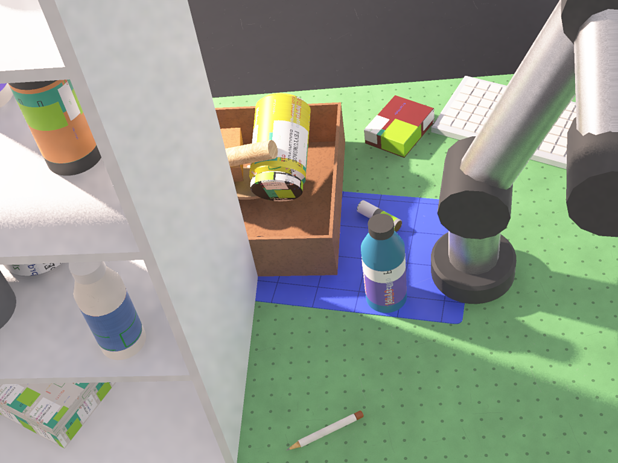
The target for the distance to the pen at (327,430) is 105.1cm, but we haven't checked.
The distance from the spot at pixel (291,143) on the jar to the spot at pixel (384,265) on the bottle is 23.2cm.
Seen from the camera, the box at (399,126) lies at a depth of 125.6cm.
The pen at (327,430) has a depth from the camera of 96.2cm.
